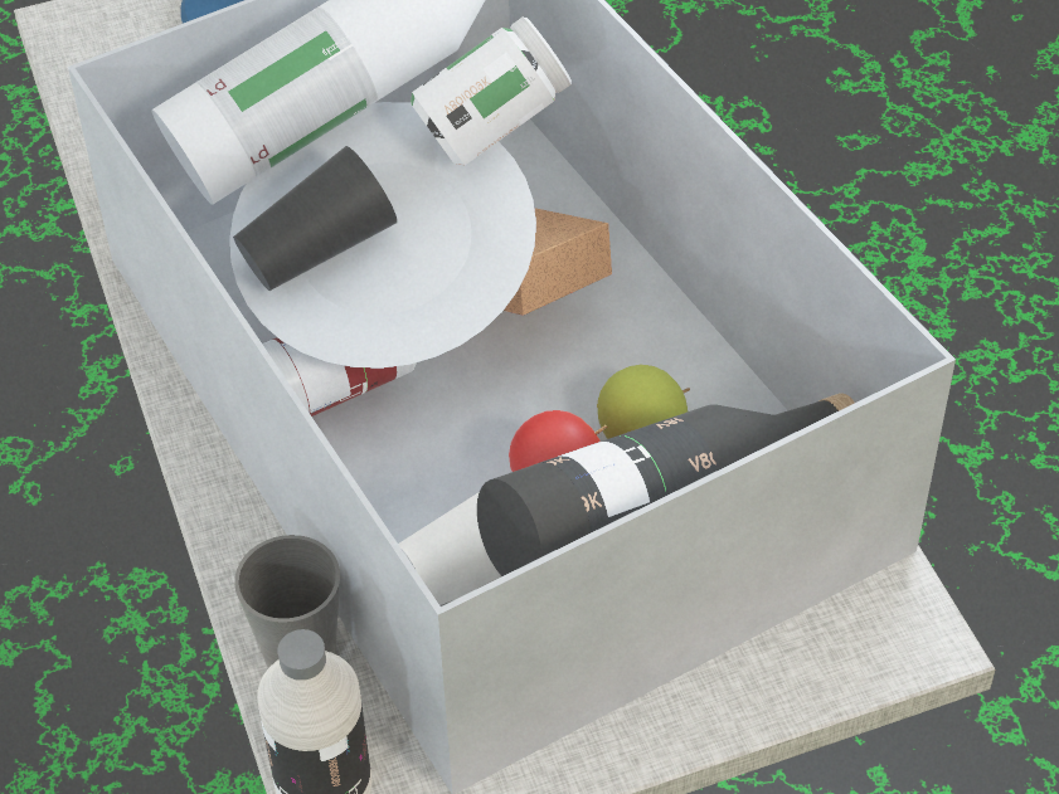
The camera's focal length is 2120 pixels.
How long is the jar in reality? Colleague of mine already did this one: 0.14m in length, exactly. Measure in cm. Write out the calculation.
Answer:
Actual size = 14.0 cm (your figure)
Answer: 14.0 cm
